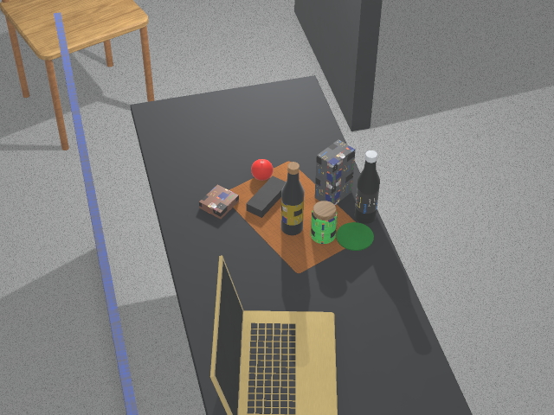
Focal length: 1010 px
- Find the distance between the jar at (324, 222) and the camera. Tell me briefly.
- Somewhere near 2.64 m.
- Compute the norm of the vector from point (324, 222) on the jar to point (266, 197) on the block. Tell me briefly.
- About 0.22 m.
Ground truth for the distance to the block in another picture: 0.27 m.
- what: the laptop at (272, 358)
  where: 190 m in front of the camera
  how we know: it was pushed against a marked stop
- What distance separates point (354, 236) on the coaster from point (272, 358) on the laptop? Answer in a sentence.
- The distance is about 0.47 m.
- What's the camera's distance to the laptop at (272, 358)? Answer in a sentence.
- That 190 m doesn't fit this picture. I'd estimate 2.43 m.
